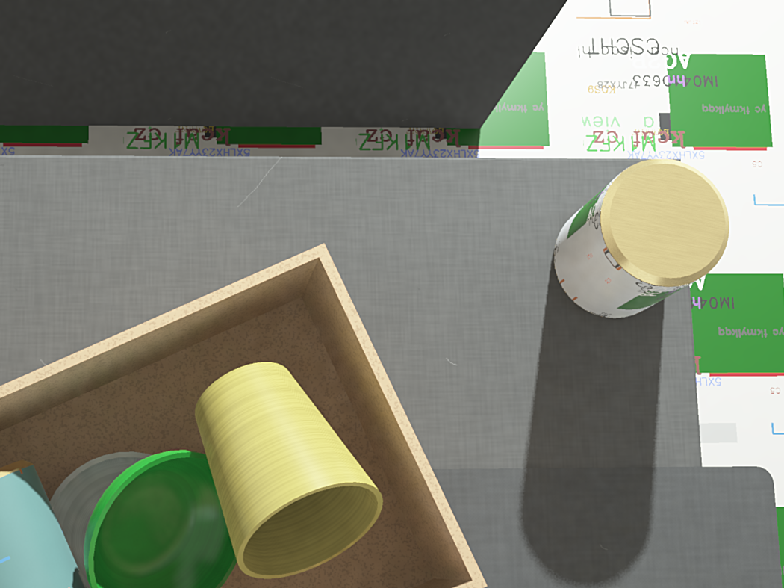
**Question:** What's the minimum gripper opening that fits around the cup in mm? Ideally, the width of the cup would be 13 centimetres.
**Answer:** I'd say 71 mm.

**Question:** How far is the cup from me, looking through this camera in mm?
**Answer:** 713 mm.

